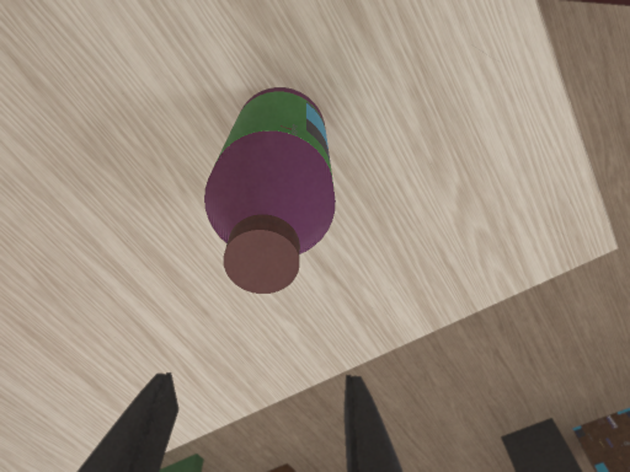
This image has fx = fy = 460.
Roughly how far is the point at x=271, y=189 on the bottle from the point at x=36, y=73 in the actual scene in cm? 22.2 centimetres.
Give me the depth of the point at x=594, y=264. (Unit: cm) 142.1 centimetres.
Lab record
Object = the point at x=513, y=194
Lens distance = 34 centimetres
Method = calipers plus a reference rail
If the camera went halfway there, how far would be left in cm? 17 centimetres.
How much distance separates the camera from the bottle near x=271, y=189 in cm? 18.5 centimetres.
